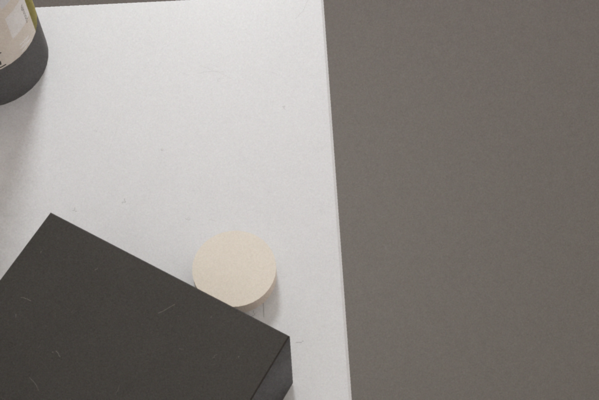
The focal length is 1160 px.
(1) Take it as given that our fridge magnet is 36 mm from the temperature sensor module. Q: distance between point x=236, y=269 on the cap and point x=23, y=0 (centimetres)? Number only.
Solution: 23.9
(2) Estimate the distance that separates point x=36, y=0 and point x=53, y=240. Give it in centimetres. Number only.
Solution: 132.6
